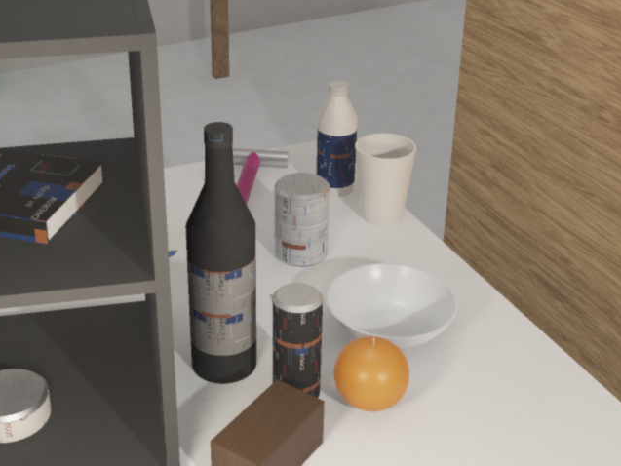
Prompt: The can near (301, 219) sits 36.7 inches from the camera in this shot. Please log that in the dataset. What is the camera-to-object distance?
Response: 36.7 inches

